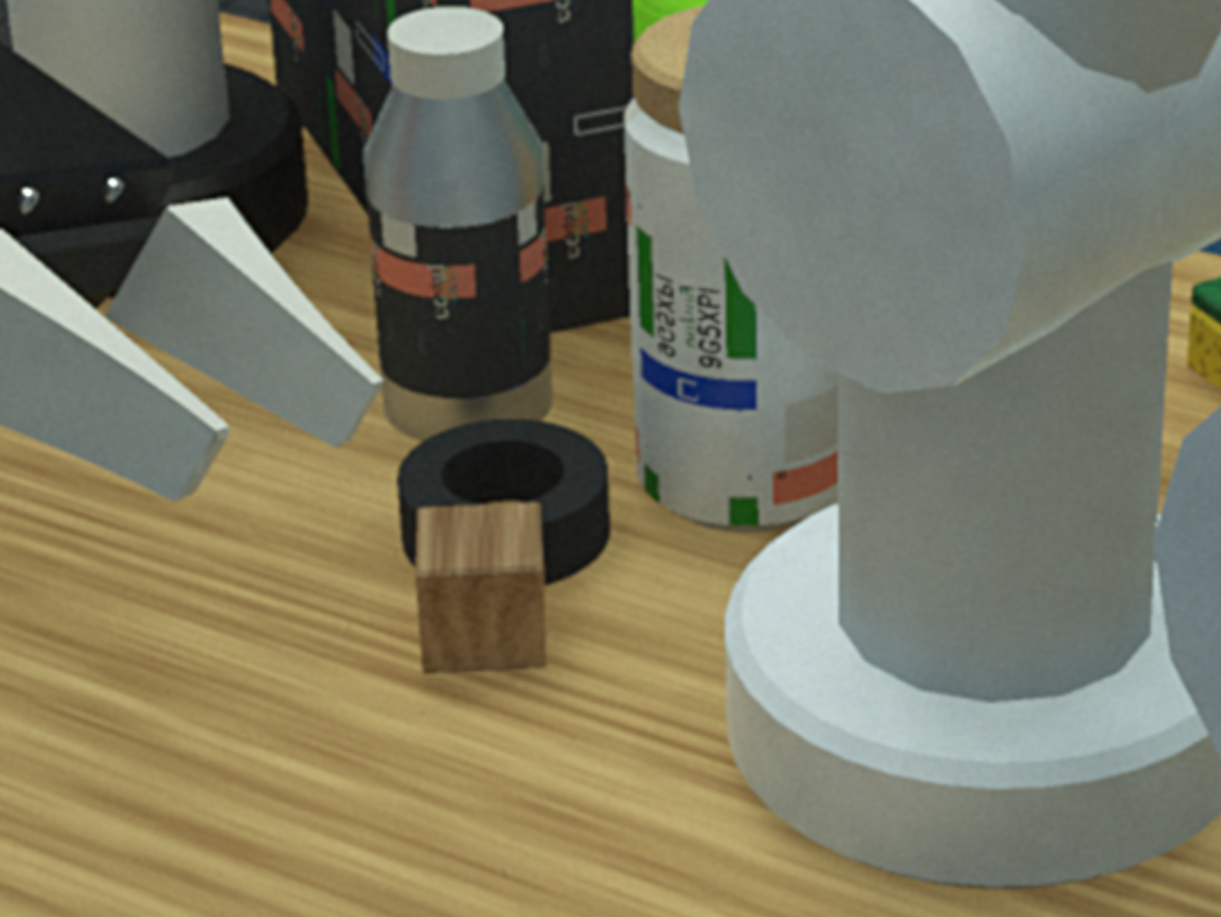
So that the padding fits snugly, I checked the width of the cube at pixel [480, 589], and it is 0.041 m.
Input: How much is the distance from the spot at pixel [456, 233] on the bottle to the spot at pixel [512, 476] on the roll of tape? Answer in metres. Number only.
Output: 0.089
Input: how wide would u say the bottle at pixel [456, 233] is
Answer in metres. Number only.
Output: 0.062
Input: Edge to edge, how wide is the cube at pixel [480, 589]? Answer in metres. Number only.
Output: 0.041
